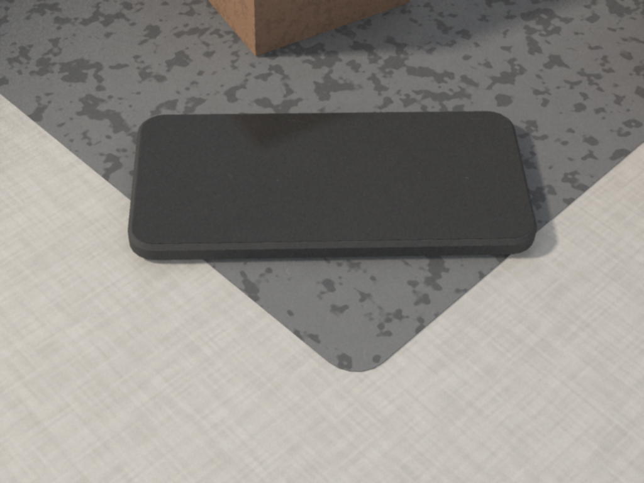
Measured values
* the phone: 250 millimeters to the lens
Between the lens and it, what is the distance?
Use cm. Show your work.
Depth ≈ 25.0 cm (given)
So the depth is 25.0 cm.
